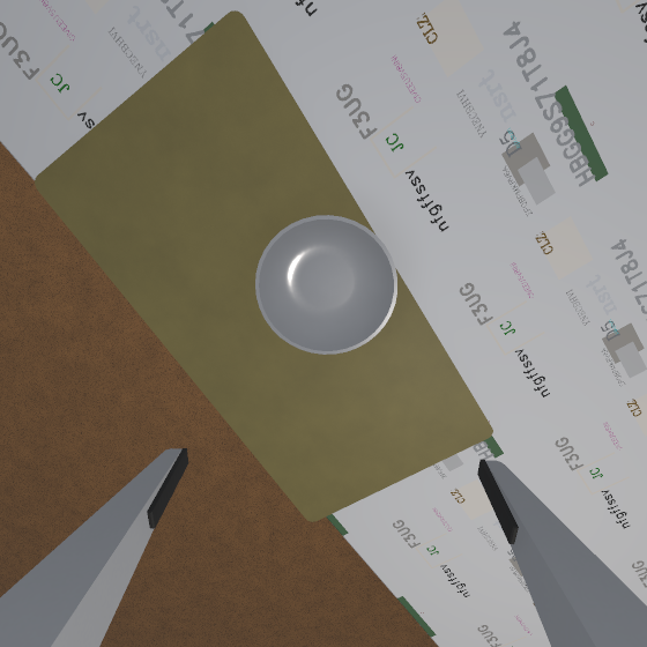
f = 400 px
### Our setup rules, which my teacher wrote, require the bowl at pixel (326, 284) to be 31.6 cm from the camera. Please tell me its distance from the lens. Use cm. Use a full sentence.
The distance between the lens and the bowl at pixel (326, 284) is 34.4 cm.

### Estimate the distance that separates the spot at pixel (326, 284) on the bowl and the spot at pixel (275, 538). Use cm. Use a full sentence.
The segment joining the spot at pixel (326, 284) on the bowl and the spot at pixel (275, 538) has a length of 135 cm.

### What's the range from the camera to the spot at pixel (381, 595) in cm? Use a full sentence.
Relative to the camera, the spot at pixel (381, 595) sits at a depth of 148.5 cm.

